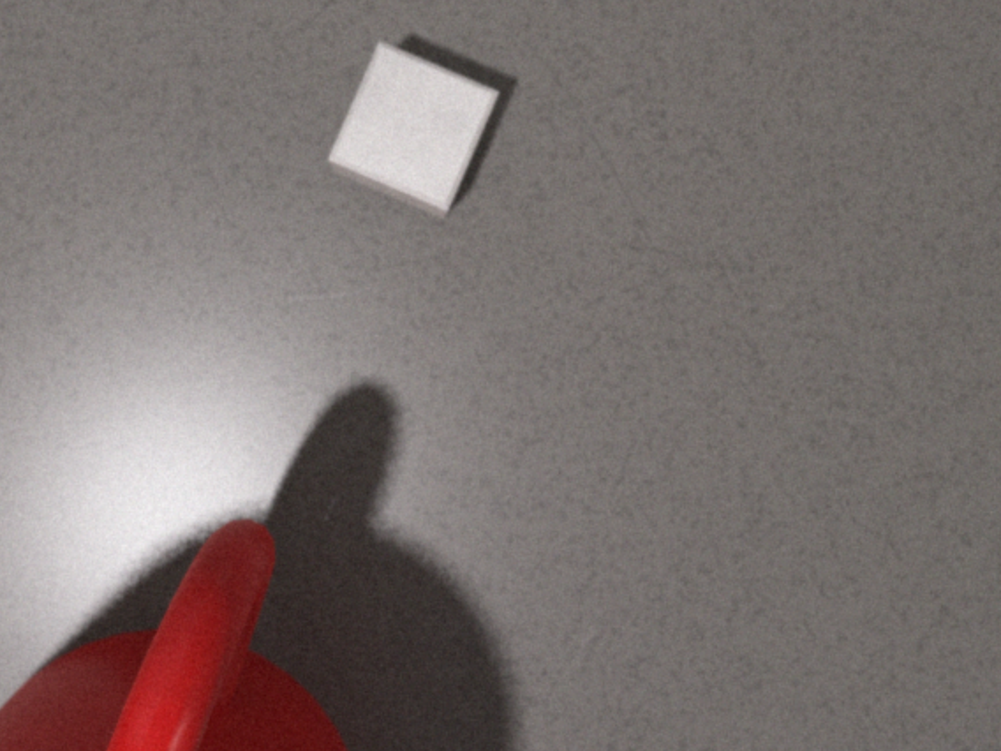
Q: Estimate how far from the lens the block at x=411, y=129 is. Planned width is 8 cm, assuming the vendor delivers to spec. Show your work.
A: Physical size ≈ 2.3 cm
Endpoints: (353, 104), (471, 155)
Size in the image = √((471 - 353)² + (155 - 104)²) = 129 px
Focal length ≈ 1090 px
Depth = focal length · physical size / size in the image = 1090 · 2.3 / 129 = 19.4 cm
